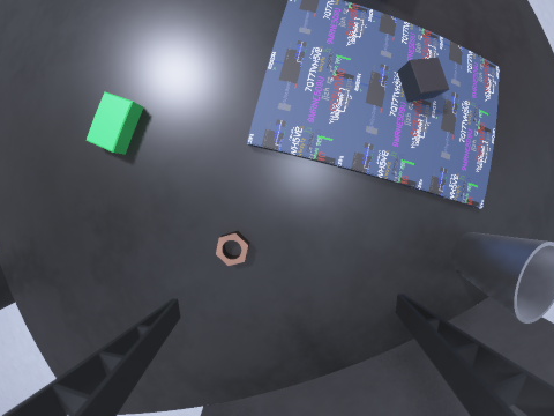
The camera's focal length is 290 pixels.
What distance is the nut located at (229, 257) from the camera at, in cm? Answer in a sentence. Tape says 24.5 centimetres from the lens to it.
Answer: It's 24.5 centimetres away.
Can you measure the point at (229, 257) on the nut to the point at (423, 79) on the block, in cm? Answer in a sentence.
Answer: I get 22.2 centimetres.
